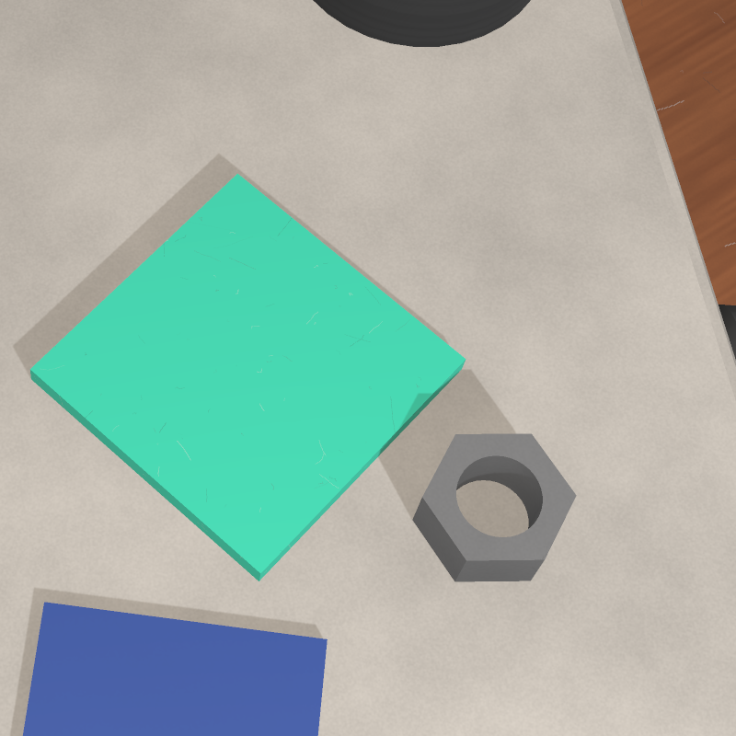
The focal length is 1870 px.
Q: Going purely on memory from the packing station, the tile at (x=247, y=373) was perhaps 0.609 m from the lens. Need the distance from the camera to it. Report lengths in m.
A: 0.471 m
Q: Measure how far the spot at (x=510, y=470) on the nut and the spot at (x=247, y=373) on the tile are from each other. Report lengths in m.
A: 0.069 m
